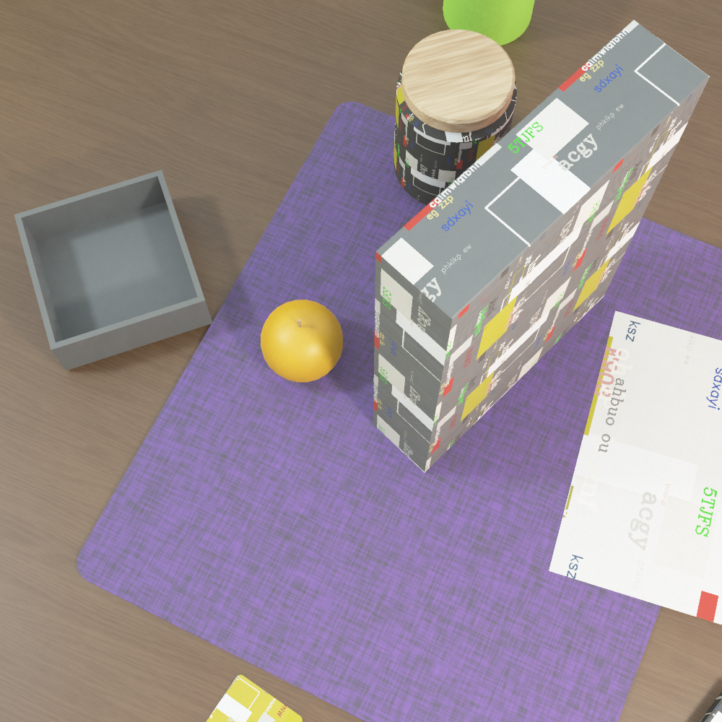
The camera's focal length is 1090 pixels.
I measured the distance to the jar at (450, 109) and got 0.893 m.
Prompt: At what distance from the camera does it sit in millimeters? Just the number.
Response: 893

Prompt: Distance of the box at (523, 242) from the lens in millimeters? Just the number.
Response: 641

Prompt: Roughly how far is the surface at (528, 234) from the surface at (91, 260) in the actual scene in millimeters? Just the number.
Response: 498

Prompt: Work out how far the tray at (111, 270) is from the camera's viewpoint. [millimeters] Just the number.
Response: 997

